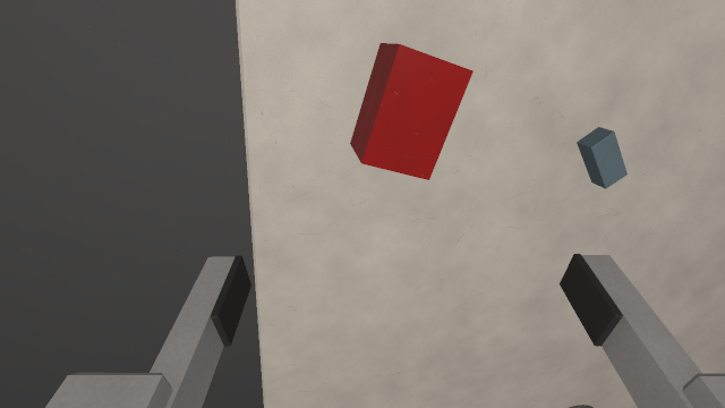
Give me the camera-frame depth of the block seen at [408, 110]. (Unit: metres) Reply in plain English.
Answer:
The distance from the camera to the block seen at [408, 110] is 0.189 meters.
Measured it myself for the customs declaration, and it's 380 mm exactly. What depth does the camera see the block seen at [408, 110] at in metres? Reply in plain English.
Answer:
The range from the camera to the block seen at [408, 110] is 0.38 meters.
